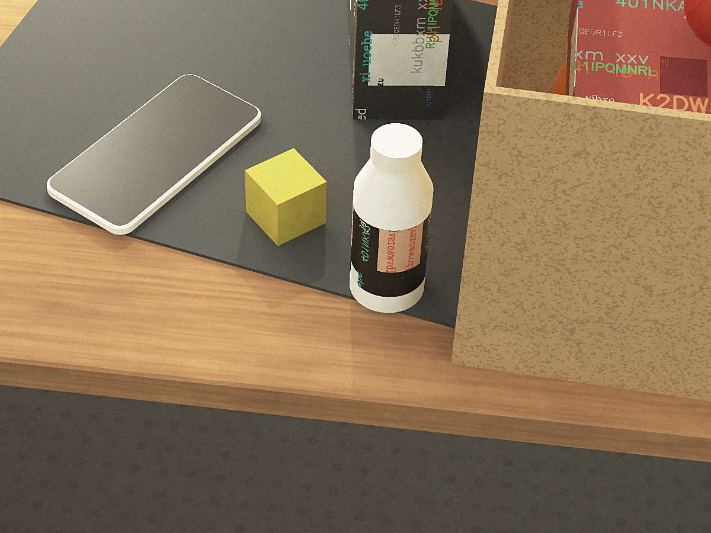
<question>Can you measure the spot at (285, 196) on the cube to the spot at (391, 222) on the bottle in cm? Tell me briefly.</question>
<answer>Around 10 centimetres, point to point.</answer>
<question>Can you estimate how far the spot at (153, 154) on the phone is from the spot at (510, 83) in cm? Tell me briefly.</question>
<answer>Somewhere around 26.8 centimetres.</answer>
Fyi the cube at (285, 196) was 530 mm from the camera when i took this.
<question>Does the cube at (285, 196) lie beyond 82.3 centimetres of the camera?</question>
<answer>no</answer>
